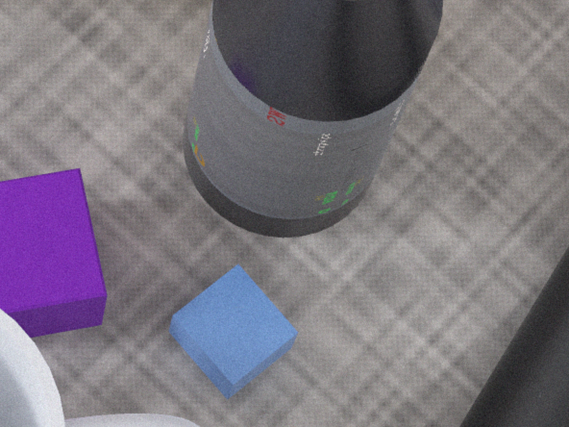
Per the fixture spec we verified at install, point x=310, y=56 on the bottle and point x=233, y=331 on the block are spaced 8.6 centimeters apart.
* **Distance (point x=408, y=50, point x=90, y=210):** 10.5 centimeters.
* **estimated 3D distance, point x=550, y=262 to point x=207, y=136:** 8.8 centimeters.
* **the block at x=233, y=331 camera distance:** 56.2 centimeters.
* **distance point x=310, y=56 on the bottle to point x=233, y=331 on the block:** 8.6 centimeters.
